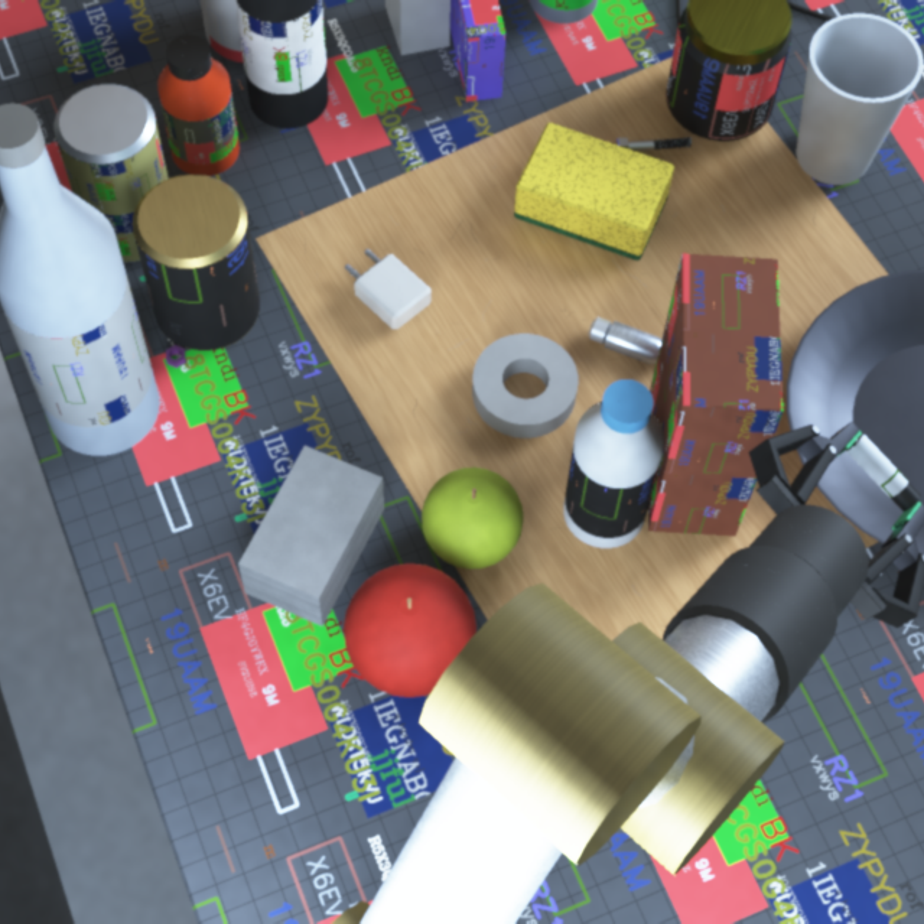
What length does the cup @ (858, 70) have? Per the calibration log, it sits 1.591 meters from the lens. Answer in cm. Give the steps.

Distance: about 159.1 cm, as given
Edge pixels: (802, 168), (888, 21)
Apparent size = sqrt((888 - 802)^2 + (168 - 21)^2) = 170 px
Focal length: about 1720 px
Actual size = distance * apparent size / focal length = 159.1 * 170 / 1720 = 15.7 cm
